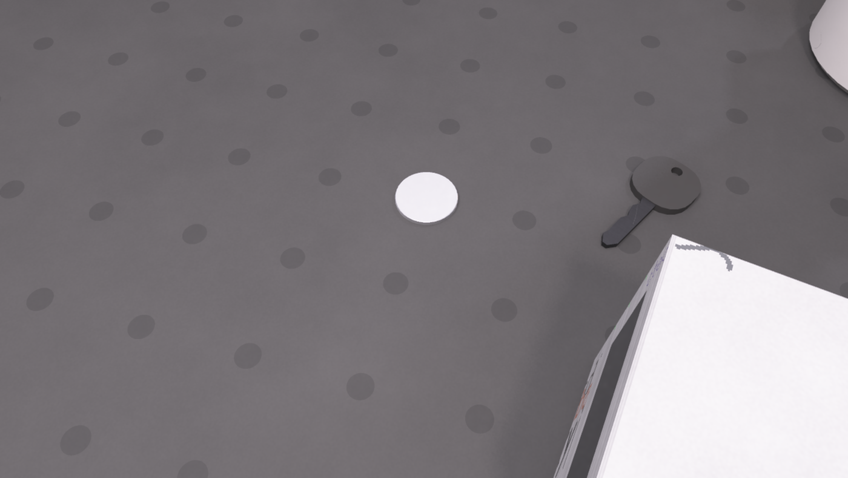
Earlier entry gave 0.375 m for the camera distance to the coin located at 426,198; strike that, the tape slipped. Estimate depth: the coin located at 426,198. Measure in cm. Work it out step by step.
Actual span ≈ 2.1 cm
Endpoints: (395, 198), (457, 198)
Apparent span = 457 - 395 = 62 px
Focal length ≈ 610 px
Distance = focal length * actual span / apparent span = 610 * 2.1 / 62 = 20.7 cm
